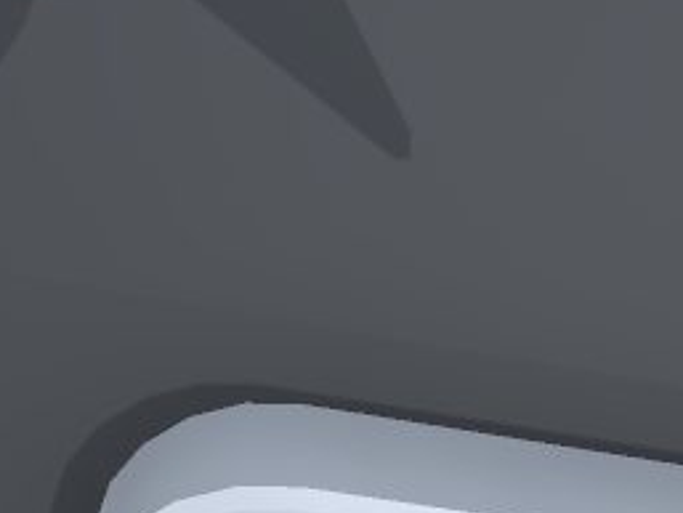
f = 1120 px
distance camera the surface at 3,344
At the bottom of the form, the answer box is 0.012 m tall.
0.242 m.
